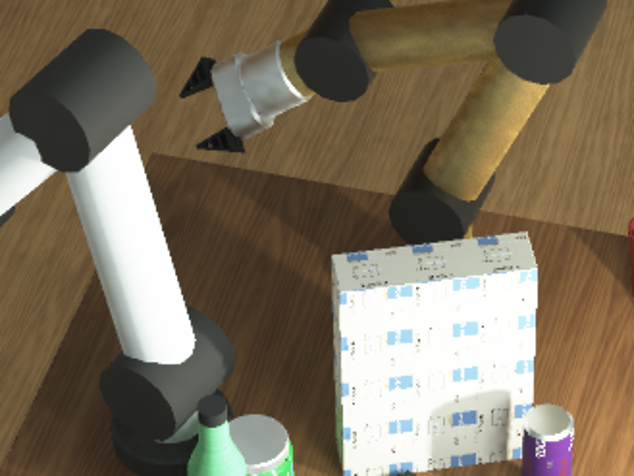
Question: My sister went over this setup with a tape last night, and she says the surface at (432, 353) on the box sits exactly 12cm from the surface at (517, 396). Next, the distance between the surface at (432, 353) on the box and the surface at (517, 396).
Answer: 12cm

